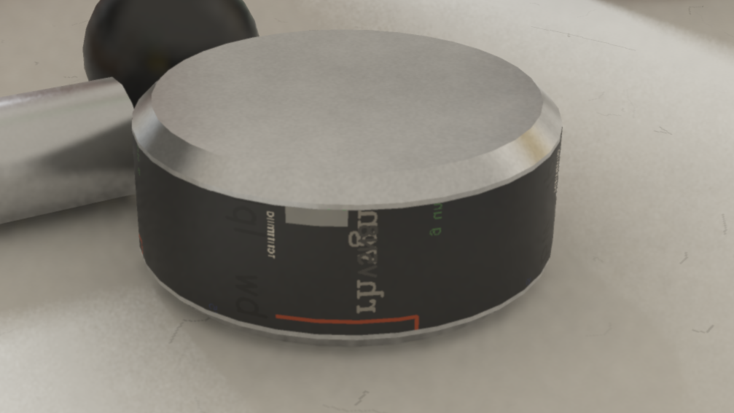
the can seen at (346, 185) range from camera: 22.5 cm
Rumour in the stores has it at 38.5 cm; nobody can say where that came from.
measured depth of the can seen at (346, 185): 22.5 cm
